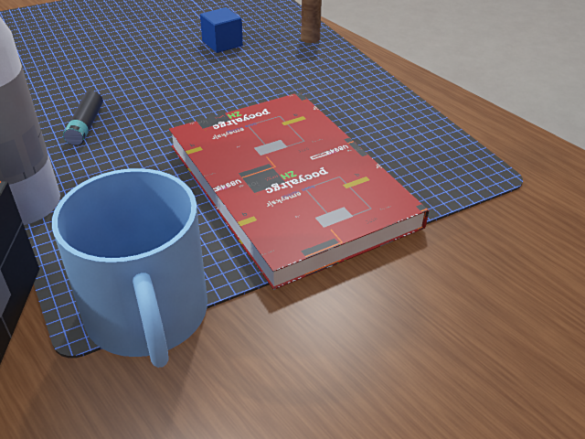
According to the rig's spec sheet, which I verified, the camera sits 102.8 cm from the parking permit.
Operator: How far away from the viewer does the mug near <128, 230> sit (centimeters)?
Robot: Approx. 42.7 cm.
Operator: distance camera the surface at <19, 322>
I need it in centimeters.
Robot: Approx. 41.6 cm.
